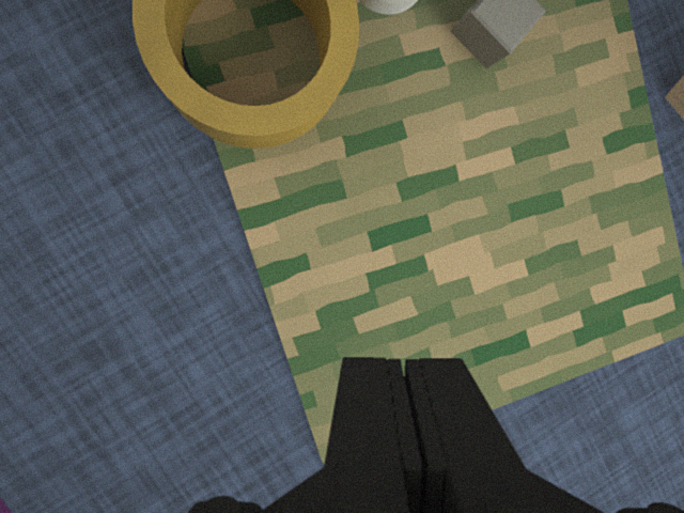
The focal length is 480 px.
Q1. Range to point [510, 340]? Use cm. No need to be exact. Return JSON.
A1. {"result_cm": 31}

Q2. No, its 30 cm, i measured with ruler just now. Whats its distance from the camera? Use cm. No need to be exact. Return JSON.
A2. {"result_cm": 30}

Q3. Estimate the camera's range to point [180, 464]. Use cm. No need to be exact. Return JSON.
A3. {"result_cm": 28}

